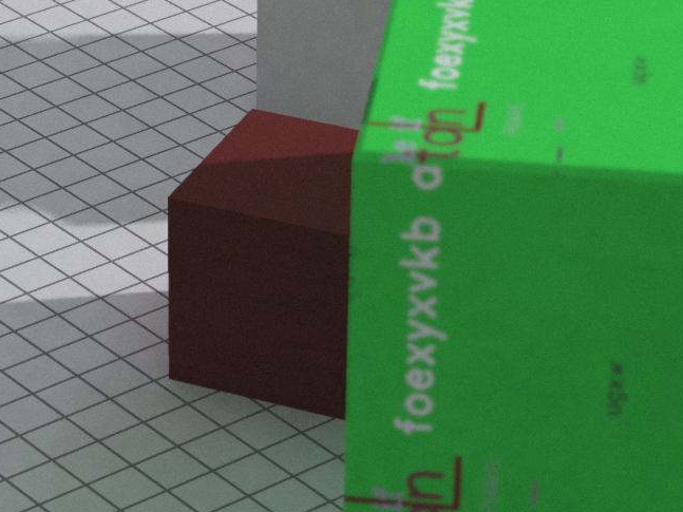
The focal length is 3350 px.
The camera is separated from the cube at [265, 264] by 55 cm.
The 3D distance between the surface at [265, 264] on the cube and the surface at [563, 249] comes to 23 cm.
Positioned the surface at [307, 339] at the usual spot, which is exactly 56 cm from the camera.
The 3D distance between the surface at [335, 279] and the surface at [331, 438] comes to 3 cm.
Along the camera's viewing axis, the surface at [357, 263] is 33 cm out.
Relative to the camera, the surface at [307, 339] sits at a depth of 56 cm.
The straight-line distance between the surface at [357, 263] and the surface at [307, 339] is 23 cm.
